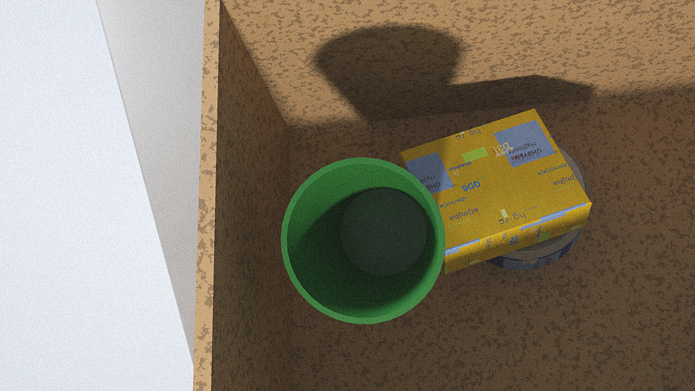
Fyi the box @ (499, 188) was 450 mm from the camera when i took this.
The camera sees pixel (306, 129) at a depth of 565 mm.
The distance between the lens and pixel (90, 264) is 1339 mm.
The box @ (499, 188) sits 450 mm from the camera.
